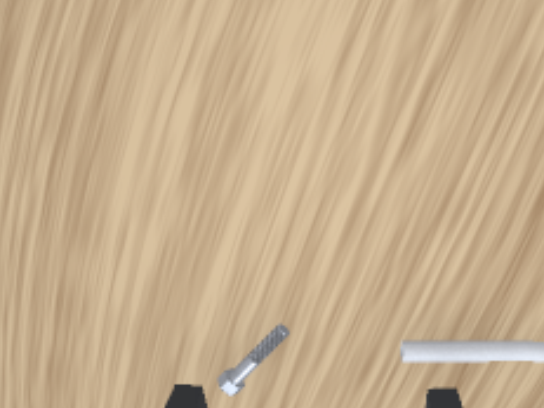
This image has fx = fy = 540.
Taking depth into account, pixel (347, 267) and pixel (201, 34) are 67 millimetres apart.
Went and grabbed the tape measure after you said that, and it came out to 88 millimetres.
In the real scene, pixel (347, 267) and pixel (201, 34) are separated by 88 millimetres, point to point.
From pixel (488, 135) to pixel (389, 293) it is 61 millimetres.
